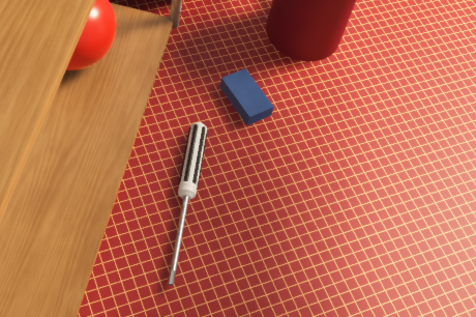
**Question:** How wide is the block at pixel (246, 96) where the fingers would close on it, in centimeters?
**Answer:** 2.7 cm.

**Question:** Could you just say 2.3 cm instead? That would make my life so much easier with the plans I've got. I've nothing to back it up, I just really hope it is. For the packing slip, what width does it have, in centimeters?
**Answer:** 2.7 cm.

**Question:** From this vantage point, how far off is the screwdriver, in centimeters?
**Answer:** 59.3 cm.

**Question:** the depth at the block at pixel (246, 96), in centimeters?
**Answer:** 65.5 cm.

